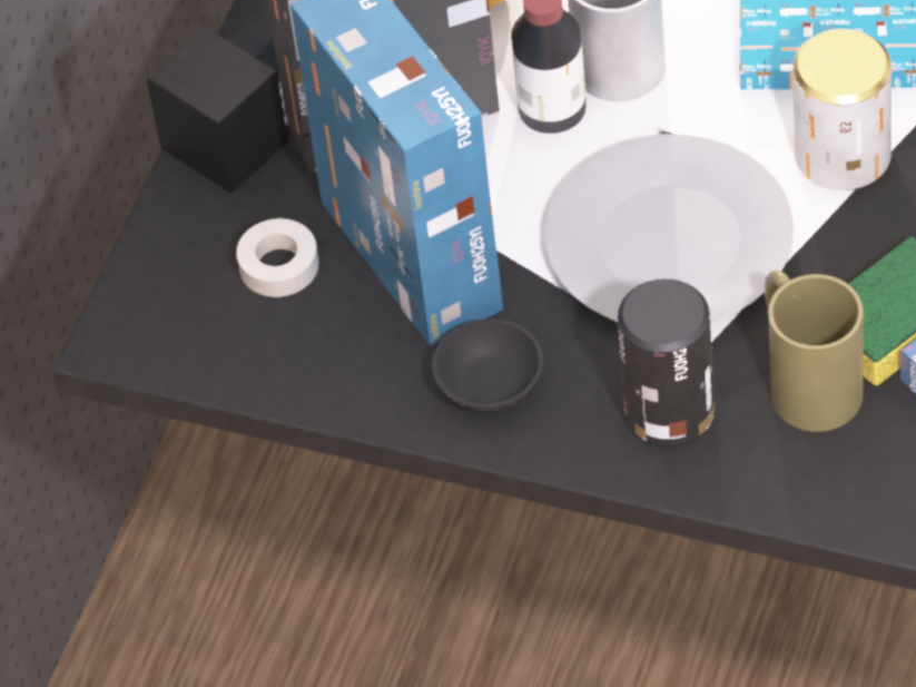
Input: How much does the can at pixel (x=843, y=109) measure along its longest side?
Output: 0.13 m
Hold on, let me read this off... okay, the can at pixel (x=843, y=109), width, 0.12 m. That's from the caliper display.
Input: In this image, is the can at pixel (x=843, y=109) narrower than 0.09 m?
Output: nope
